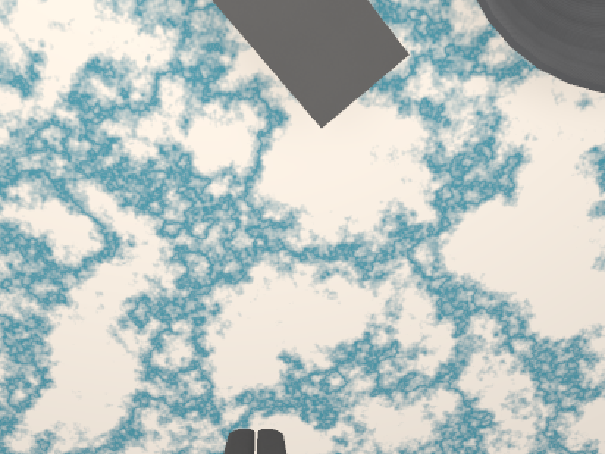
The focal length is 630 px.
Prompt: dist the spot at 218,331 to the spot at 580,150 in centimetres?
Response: 21.4 cm

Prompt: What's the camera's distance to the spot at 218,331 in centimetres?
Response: 35.3 cm

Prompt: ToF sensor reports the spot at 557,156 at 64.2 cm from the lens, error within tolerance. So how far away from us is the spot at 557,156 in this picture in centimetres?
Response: 64.2 cm

